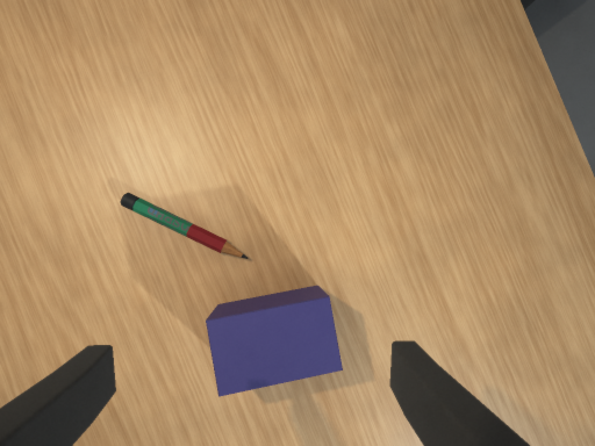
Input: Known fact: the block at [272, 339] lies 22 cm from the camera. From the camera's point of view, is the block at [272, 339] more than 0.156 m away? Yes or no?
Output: Yes
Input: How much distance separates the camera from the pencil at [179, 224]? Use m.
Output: 0.263 m from the camera.
